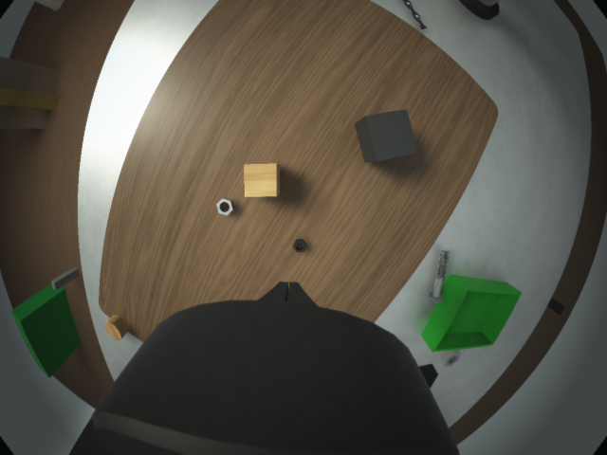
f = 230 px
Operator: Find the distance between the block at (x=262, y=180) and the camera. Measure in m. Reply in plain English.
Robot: I'd say 0.199m.
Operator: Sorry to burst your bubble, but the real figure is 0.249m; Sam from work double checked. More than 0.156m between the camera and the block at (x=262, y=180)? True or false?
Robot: True
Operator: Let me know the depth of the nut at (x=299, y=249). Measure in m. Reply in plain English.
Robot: 0.305m from the camera.
